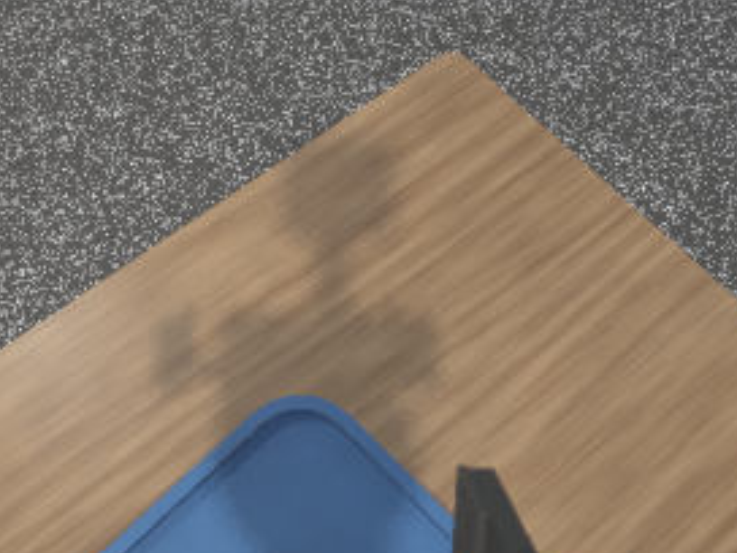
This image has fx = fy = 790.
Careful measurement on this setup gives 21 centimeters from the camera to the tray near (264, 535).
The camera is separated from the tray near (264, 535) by 21 centimeters.
